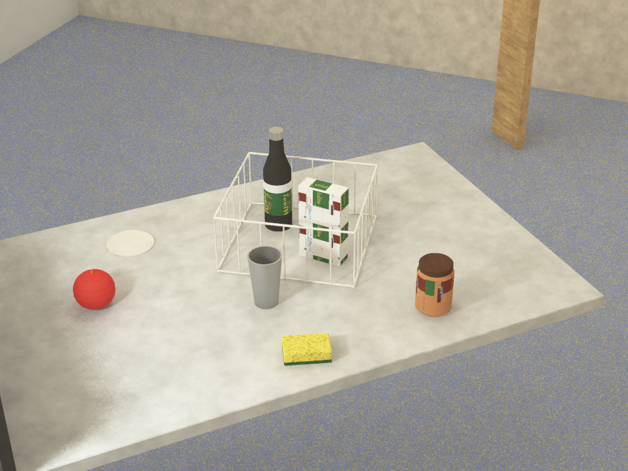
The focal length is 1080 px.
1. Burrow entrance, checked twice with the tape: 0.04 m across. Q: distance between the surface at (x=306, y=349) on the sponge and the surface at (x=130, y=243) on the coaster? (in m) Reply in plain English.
The surface at (x=306, y=349) on the sponge and the surface at (x=130, y=243) on the coaster are 0.54 m apart.
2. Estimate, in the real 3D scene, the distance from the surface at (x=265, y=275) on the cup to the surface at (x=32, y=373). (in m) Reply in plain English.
The distance from the surface at (x=265, y=275) on the cup to the surface at (x=32, y=373) is 0.46 m.
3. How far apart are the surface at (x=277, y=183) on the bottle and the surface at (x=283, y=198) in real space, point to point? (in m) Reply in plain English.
Measured point to point, the surface at (x=277, y=183) on the bottle and the surface at (x=283, y=198) are 0.04 m apart.
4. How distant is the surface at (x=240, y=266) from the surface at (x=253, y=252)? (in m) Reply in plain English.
As the crow flies, the surface at (x=253, y=252) to the surface at (x=240, y=266) is 0.12 m.
